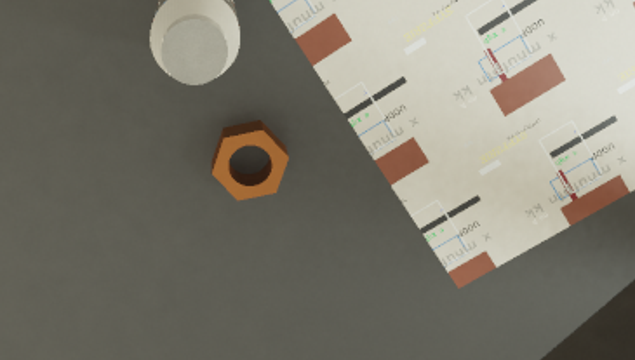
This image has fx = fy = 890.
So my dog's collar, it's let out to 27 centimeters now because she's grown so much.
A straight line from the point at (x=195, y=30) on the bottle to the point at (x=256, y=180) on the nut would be 14 centimeters long.
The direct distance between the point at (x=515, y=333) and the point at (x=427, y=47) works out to 19 centimeters.
